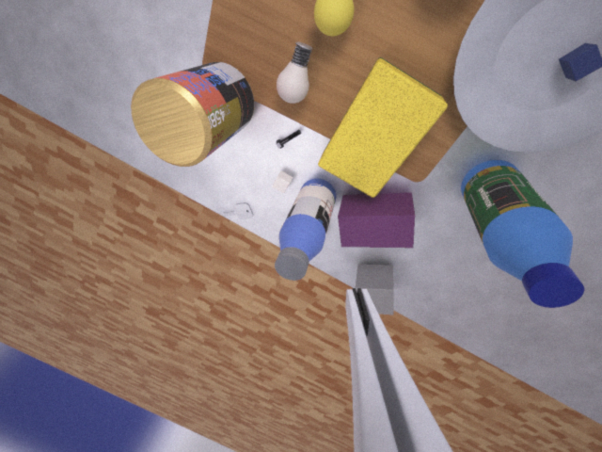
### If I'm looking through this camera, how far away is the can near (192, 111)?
~23.4 centimeters

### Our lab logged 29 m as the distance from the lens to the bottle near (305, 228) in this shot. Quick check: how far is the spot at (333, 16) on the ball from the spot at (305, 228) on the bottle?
~18.1 centimeters

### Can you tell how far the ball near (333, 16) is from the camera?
~24.1 centimeters

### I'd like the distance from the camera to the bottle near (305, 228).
Roughly 28.6 centimeters. The 29 m figure must have the wrong number or unit.

